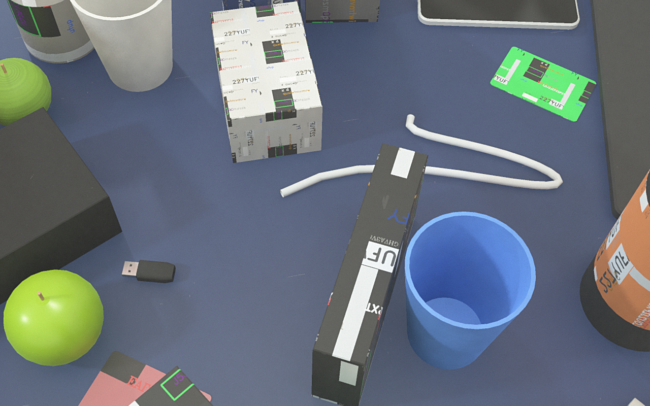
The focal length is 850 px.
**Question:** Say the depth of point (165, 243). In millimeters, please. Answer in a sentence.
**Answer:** The depth of point (165, 243) is 700 mm.

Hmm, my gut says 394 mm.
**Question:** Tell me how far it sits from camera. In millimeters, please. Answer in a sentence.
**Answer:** Along the camera's viewing axis, point (165, 243) is 700 mm out.

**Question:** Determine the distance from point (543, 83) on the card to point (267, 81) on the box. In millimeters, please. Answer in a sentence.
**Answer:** Between point (543, 83) on the card and point (267, 81) on the box, the distance is 266 mm.

